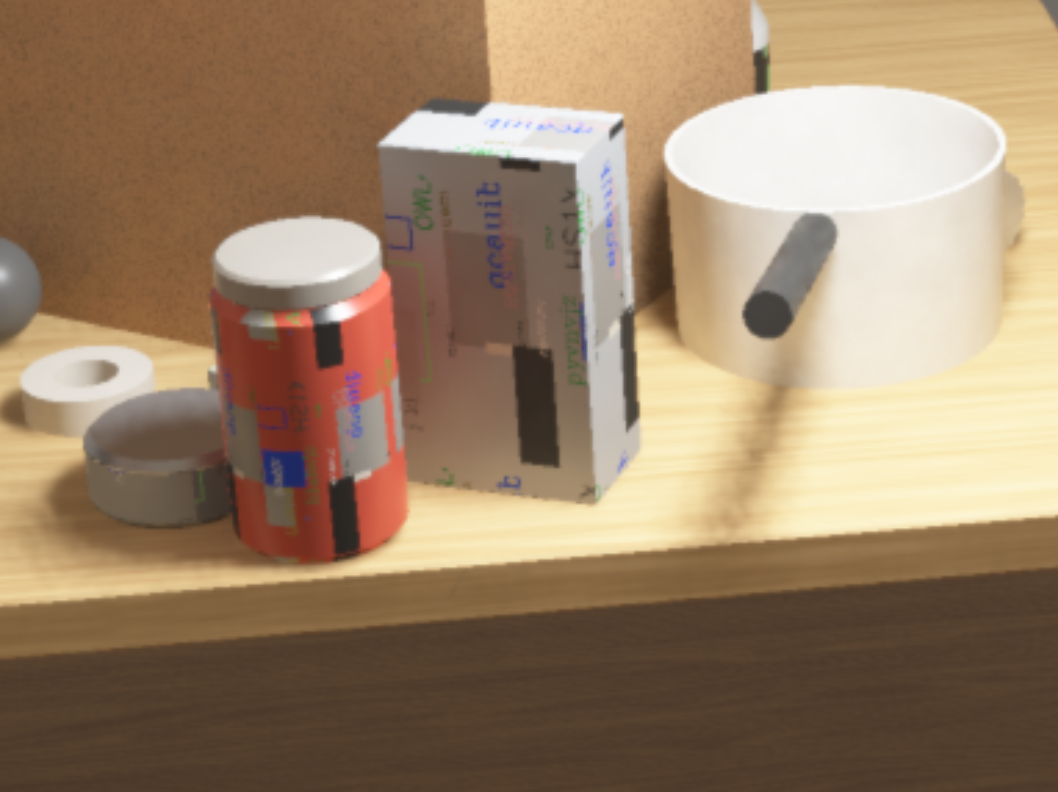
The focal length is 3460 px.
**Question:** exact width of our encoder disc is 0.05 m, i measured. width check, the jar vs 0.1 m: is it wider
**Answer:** no

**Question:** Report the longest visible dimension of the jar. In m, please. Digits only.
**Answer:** 0.15

